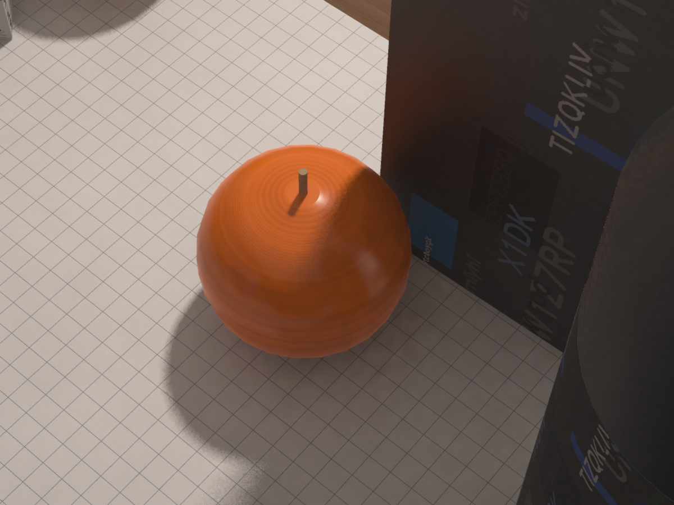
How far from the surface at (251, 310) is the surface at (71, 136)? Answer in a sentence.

From the surface at (71, 136) to the surface at (251, 310) it is 12 centimeters.

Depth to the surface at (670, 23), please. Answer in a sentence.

In camera coordinates, the surface at (670, 23) has a depth of 29 centimeters.

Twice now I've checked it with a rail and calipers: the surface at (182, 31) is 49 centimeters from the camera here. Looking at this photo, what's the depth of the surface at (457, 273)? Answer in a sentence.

Seen from the camera, the surface at (457, 273) lies at a depth of 42 centimeters.

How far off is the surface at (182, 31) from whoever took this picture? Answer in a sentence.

The camera is separated from the surface at (182, 31) by 49 centimeters.

